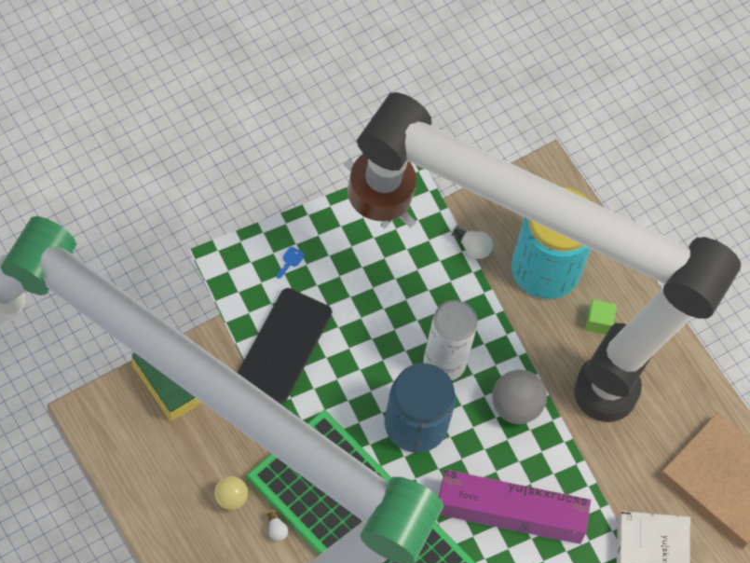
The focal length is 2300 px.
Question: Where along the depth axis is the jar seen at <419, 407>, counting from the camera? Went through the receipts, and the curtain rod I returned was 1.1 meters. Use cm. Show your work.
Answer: Real size ≈ 7.6 cm
Endpoints: (388, 400), (451, 415)
Apparent size = √((451 - 388)² + (415 - 400)²) = 65 px
Depth = focal length · real size / apparent size = 2300 · 7.6 / 65 = 268.9 cm
